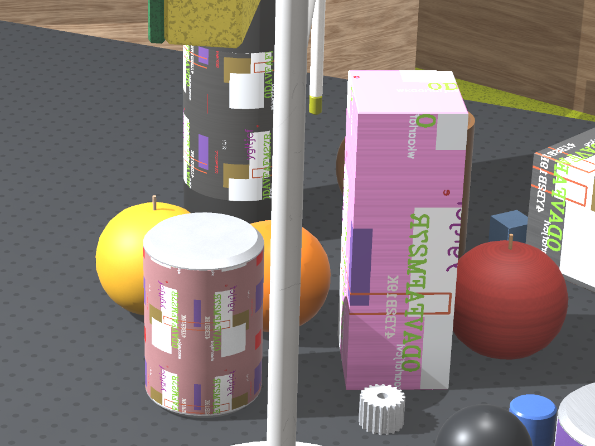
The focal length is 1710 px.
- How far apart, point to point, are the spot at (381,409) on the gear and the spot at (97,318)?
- Looks like 9.2 inches.
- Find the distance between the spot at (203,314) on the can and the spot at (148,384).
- Close to 3 inches.
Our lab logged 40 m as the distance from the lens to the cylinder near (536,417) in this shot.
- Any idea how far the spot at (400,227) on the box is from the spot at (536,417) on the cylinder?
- I'd say 5.5 inches.
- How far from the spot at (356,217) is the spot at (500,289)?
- 4.6 inches or so.
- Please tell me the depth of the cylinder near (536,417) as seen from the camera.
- It looks closer to 40.4 inches, so I'd double-check that 40 m.
